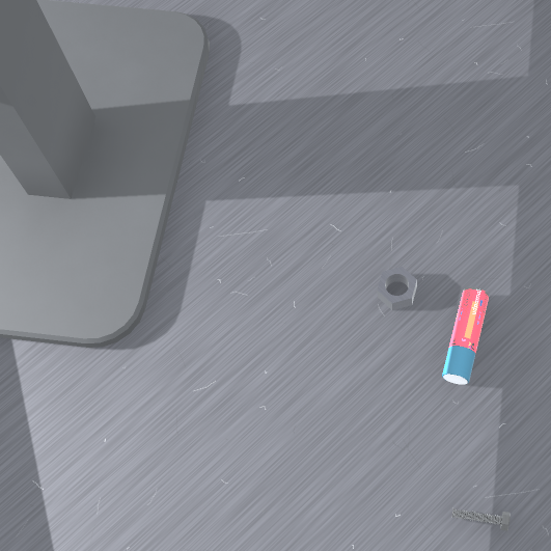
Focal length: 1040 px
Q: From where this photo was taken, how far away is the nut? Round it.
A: about 22 inches
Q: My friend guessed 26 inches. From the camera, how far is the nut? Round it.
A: about 22 inches
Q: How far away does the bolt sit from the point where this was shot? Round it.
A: about 20 inches
